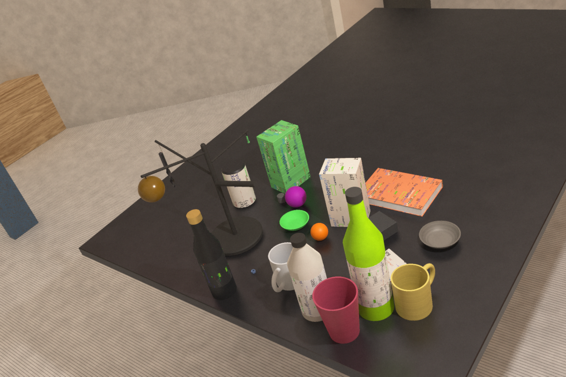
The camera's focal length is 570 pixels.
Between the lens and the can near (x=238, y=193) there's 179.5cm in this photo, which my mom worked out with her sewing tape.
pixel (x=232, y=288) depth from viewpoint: 151.6cm
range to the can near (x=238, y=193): 179.5cm
